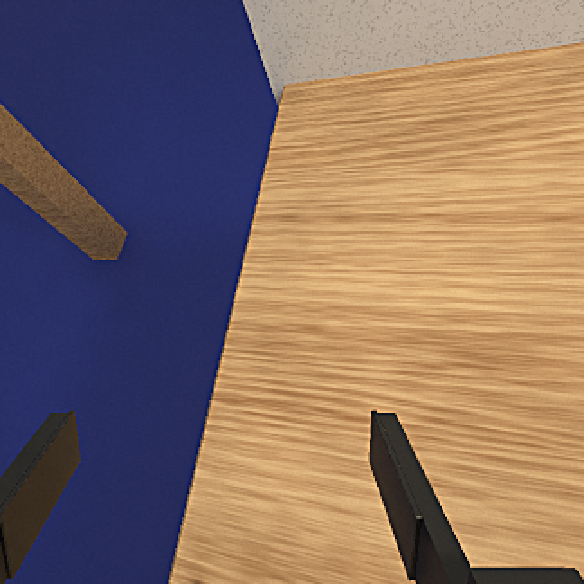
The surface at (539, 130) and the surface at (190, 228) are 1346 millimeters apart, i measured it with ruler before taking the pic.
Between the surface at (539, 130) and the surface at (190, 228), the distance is 1346 millimeters.
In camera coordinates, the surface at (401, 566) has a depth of 186 millimeters.
